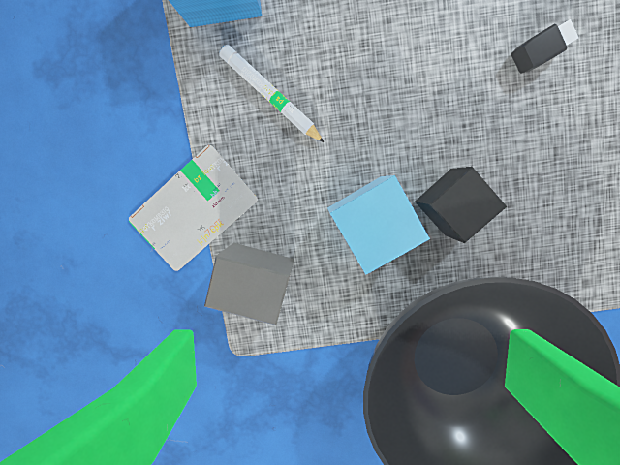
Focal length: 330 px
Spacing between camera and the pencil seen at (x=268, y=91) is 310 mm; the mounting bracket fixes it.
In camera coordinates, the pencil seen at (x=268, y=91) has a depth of 310 mm.
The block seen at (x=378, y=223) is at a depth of 277 mm.
